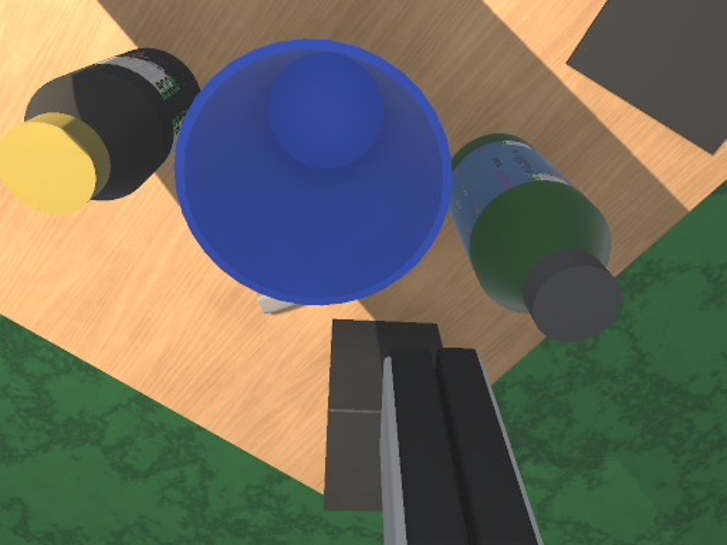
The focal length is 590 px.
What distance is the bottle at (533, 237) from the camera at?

211 millimeters.

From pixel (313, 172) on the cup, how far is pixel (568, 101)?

132 millimeters.

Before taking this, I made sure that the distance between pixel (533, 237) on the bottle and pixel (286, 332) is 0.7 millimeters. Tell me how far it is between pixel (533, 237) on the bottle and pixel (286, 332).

It looks closer to 182 millimeters, so I'd double-check that 0.7 millimeters.

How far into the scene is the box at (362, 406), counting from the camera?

277 millimeters.

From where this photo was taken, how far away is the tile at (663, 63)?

282 millimeters.

